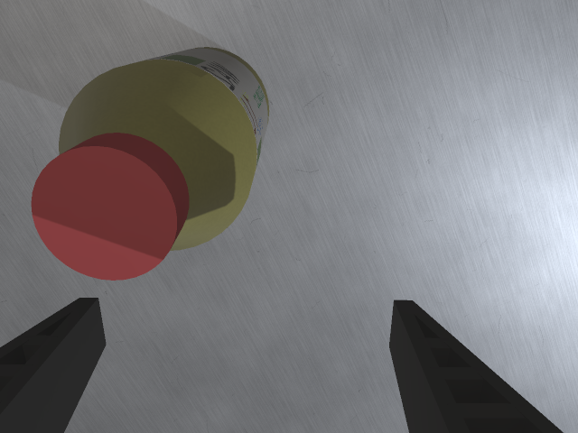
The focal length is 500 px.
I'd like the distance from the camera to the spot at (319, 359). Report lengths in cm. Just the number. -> 28.5
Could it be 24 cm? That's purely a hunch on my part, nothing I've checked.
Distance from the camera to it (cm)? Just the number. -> 28.5
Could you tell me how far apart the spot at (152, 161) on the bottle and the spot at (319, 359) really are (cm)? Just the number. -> 20.9
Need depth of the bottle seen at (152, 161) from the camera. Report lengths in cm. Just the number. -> 10.3
